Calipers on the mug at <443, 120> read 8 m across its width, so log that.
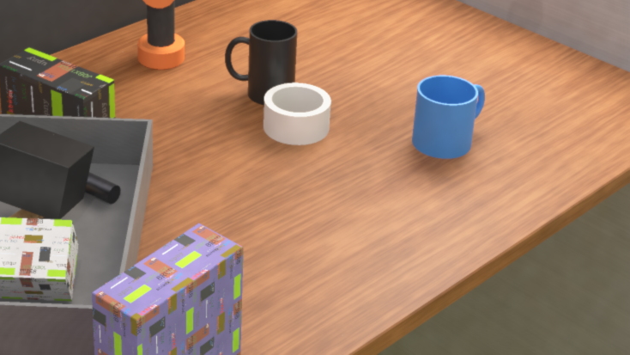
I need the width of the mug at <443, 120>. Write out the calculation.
8 m can't be right, so I'll go by the picture.
Depth ≈ 173.6 cm
Opposite edges: (414, 113), (474, 120)
Size in the image = sqrt((474 - 414)^2 + (120 - 113)^2) = 60 px
Focal length ≈ 1230 px
Actual size = depth * size in the image / focal length = 173.6 * 60 / 1230 = 8.5 cm
